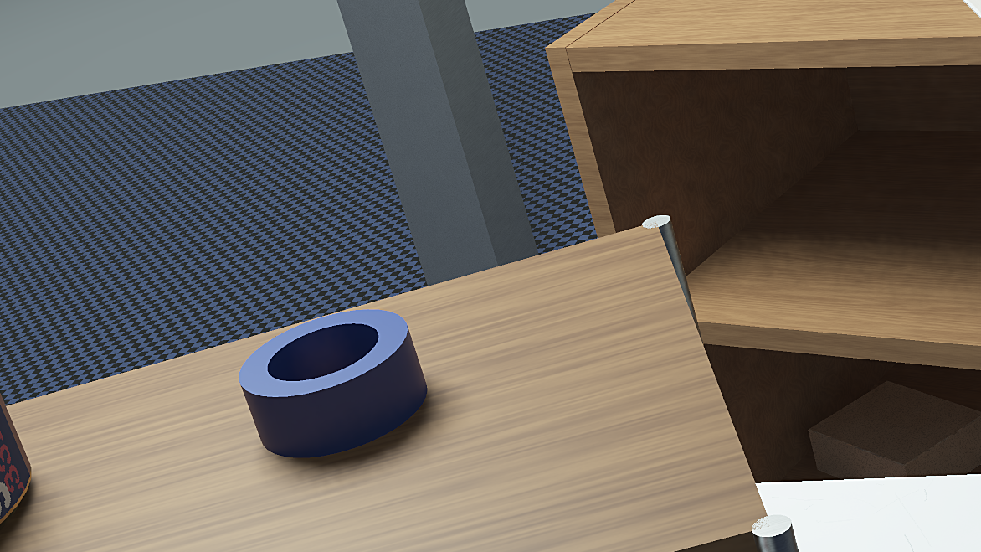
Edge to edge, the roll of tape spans 0.047 metres.
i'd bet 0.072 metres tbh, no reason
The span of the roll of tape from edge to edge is 0.047 metres.
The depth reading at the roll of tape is 0.537 metres.
